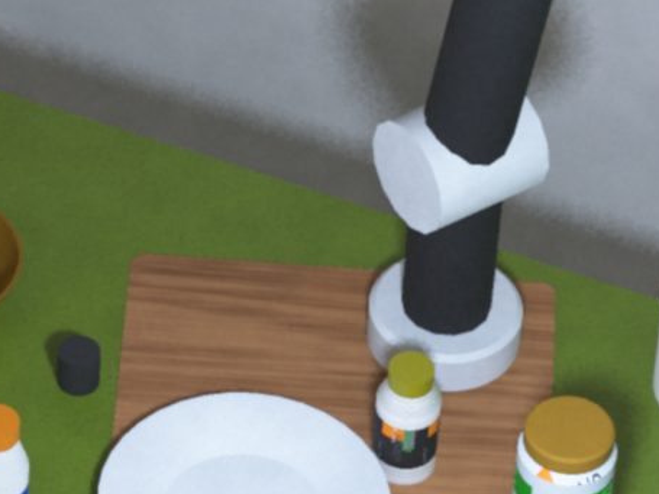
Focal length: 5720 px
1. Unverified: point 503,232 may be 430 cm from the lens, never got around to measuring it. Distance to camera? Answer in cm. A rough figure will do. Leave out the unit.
427
